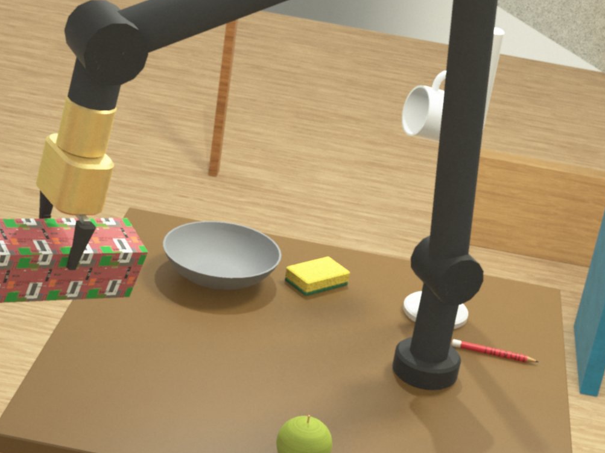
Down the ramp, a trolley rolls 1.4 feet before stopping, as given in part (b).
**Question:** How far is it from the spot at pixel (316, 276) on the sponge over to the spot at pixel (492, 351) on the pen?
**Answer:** 1 foot

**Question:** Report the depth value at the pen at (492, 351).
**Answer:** 6.4 feet

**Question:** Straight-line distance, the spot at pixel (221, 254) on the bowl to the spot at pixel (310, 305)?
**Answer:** 0.6 feet

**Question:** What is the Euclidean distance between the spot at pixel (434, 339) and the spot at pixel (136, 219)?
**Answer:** 2 feet

